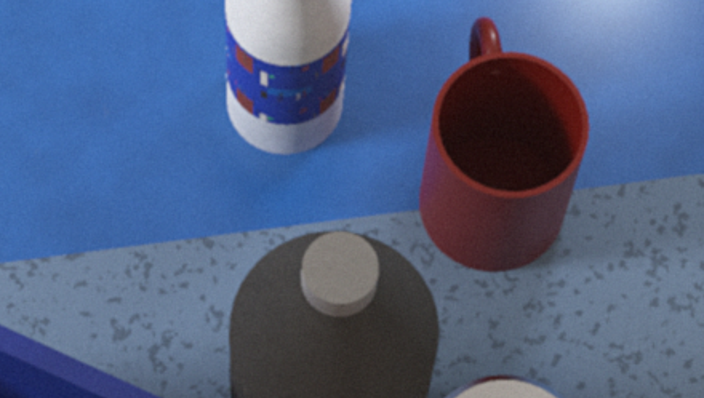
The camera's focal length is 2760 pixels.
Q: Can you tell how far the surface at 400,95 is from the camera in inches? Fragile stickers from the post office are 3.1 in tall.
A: That's 56.9 in.
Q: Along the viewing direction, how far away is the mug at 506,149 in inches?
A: It's about 56.4 in away.
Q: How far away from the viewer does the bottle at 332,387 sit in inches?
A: Its depth is about 44.2 in.
